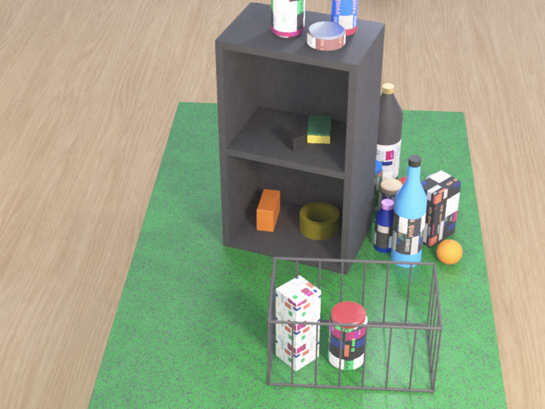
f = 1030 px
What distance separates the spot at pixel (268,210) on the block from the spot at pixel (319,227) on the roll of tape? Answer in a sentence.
My estimate is 0.14 metres.
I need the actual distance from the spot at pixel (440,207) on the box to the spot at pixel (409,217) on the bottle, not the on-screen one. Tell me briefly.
Close to 0.13 metres.
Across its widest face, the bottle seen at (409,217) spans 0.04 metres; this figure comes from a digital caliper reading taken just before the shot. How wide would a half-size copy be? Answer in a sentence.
That comes to 0.02 metres.
